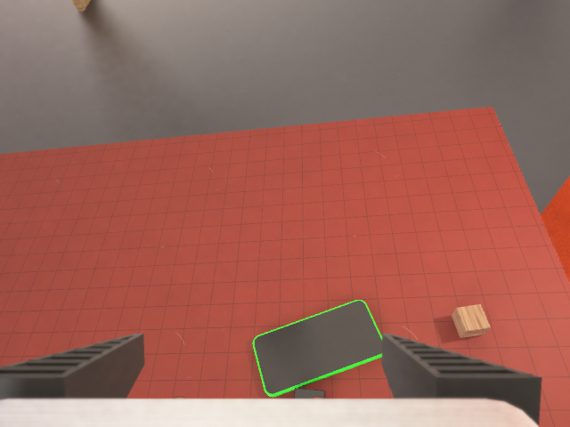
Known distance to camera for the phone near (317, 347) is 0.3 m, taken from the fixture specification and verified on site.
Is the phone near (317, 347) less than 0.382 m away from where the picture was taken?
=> Yes
